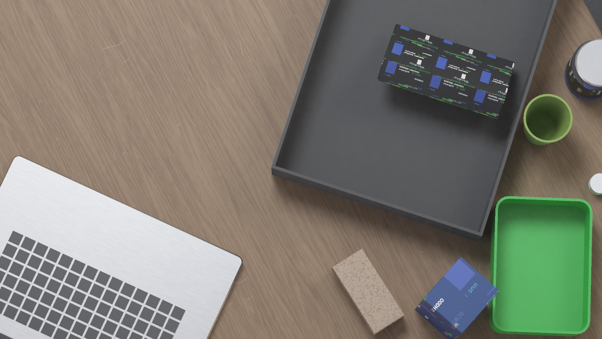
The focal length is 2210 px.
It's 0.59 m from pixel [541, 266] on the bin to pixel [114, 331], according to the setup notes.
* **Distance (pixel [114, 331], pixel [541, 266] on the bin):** 0.59 m
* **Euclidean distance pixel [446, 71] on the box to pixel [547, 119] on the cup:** 0.17 m
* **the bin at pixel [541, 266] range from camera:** 3.03 m
